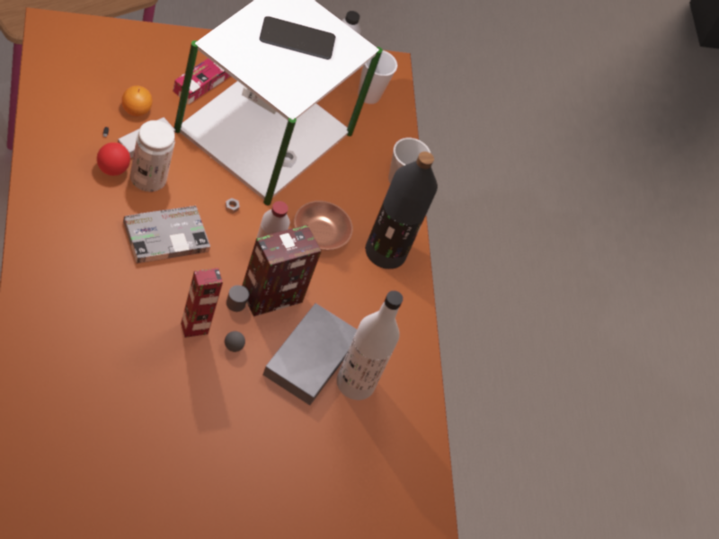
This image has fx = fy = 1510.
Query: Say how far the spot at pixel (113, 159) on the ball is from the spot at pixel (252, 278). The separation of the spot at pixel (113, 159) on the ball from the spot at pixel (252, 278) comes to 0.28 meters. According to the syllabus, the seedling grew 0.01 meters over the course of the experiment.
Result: 0.28 meters
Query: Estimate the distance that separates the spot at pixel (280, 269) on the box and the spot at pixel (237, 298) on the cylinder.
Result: Roughly 0.1 meters
